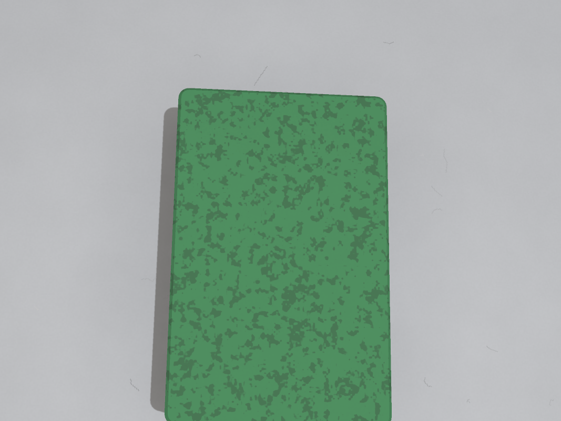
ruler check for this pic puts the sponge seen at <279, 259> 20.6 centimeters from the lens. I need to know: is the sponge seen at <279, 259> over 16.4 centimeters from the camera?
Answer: Yes.
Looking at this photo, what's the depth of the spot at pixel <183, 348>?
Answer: 19.8 centimeters from the camera.
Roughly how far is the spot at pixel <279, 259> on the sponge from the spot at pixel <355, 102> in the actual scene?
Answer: 5.4 centimeters
